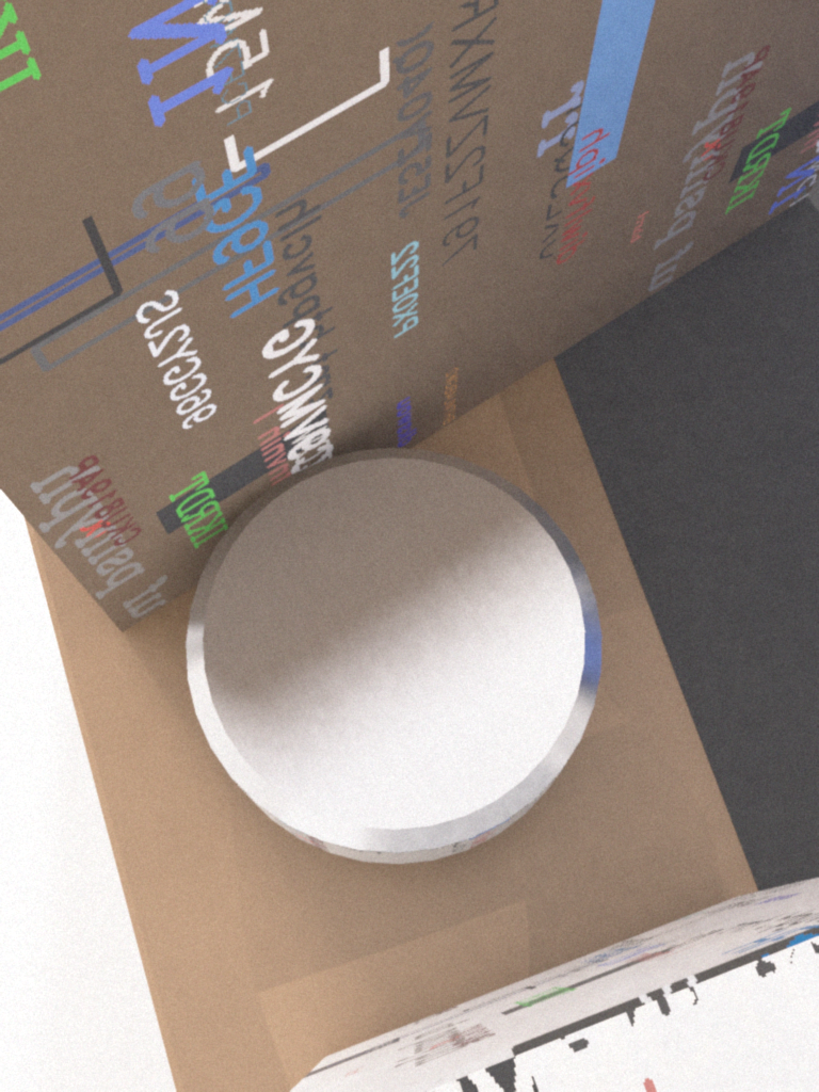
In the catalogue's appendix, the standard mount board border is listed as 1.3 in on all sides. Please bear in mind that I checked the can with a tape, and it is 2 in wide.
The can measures 2 in across.
